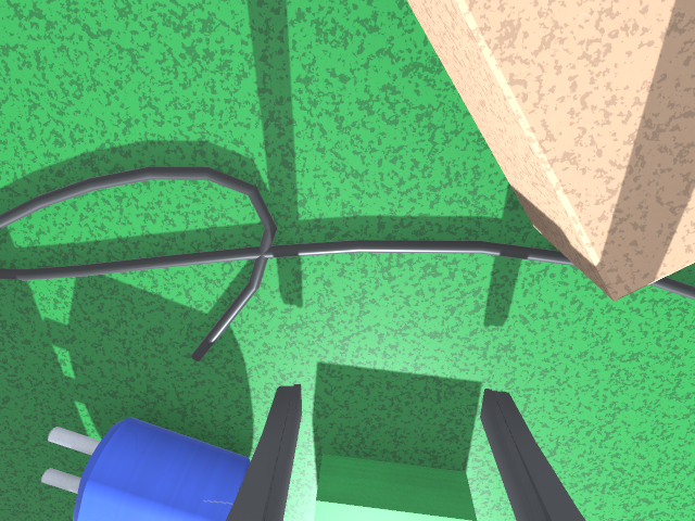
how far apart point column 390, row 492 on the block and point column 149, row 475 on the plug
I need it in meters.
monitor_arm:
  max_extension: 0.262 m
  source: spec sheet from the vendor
0.071 m

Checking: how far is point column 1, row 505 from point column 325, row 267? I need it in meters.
0.163 m

